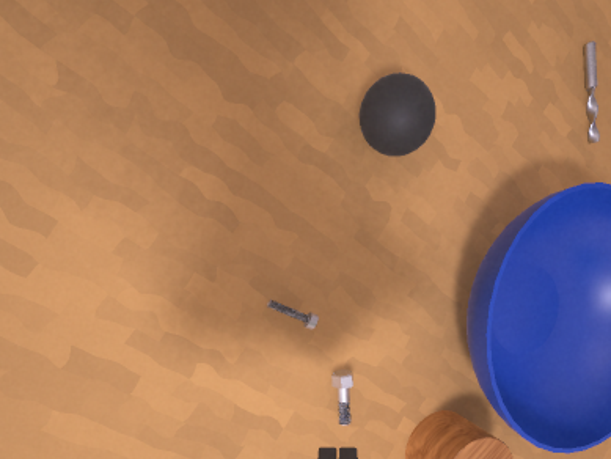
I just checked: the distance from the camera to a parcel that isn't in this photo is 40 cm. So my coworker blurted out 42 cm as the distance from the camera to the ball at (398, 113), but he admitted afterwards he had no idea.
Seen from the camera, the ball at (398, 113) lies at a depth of 20 cm.
